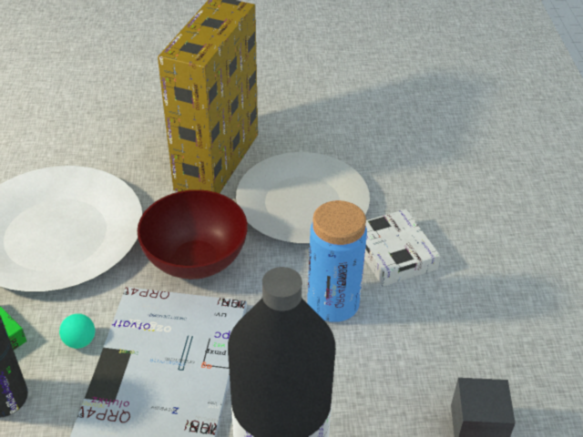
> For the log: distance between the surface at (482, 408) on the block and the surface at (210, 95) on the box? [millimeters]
About 486 millimeters, straight-line.
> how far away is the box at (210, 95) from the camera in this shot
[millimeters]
I'd say 1018 millimeters.
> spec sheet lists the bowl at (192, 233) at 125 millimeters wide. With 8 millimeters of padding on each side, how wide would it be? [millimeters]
That would be 141 millimeters.
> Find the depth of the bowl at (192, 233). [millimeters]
The camera is 1009 millimeters from the bowl at (192, 233).
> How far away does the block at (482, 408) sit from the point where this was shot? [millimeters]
The camera is 787 millimeters from the block at (482, 408).
